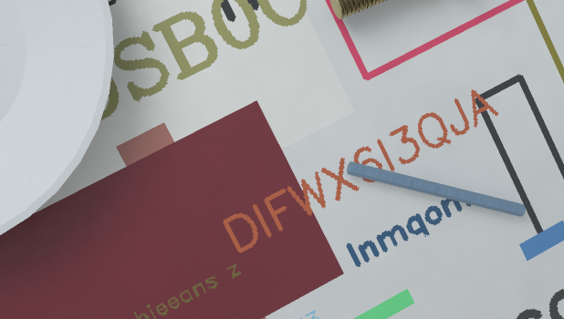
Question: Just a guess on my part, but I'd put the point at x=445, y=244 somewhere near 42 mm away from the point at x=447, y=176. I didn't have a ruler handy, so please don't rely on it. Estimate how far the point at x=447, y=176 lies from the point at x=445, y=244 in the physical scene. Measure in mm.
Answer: It's about 31 mm.

